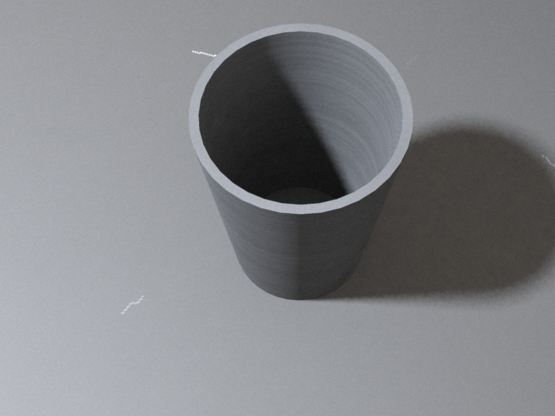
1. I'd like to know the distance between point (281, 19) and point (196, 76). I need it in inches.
1.7
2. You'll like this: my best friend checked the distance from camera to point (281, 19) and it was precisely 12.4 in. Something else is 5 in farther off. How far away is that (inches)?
17.4
